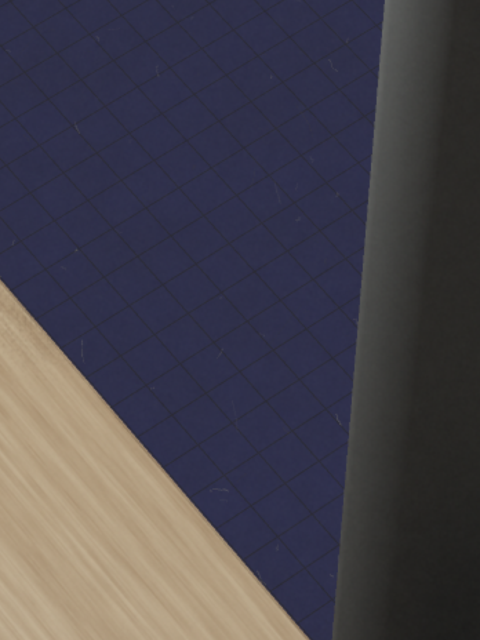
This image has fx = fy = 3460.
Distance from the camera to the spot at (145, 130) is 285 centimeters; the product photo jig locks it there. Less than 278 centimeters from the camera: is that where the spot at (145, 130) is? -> No.
